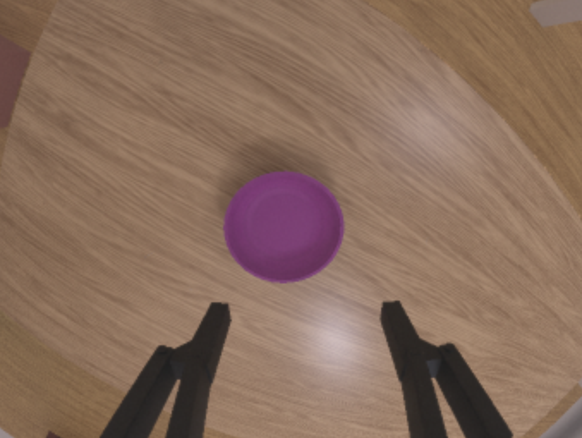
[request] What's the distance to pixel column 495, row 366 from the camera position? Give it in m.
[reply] 0.354 metres.
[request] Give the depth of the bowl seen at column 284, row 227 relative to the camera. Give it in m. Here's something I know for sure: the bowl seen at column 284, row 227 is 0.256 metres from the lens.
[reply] 0.256 metres.
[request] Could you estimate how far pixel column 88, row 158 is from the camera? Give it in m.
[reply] 0.231 metres.
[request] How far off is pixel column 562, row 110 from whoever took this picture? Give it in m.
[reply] 1.015 metres.
